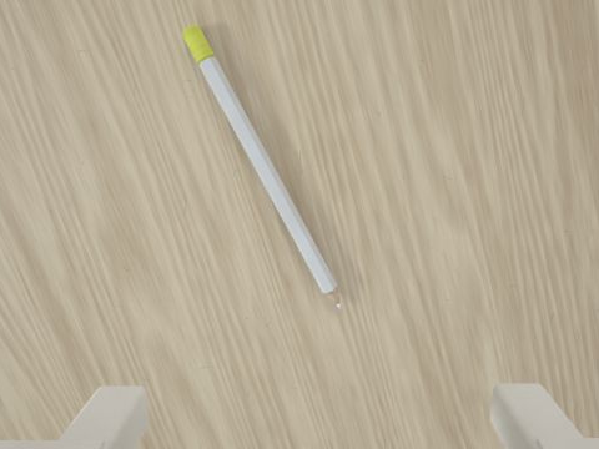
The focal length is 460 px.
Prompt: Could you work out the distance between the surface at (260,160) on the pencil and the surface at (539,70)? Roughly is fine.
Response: Around 13 cm.

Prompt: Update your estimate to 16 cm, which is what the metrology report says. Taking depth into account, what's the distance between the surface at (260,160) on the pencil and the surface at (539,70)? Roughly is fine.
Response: 16 cm.

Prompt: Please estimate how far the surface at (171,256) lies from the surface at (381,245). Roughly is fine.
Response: Around 13 cm.

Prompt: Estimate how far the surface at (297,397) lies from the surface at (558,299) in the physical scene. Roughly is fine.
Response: Around 17 cm.

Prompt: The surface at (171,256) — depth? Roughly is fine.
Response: Around 28 cm.

